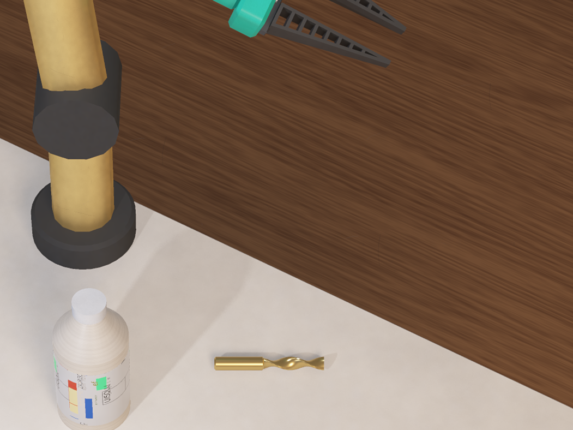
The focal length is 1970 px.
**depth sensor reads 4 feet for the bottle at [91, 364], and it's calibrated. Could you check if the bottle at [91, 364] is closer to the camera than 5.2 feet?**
Yes.

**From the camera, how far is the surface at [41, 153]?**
Around 7.4 feet.

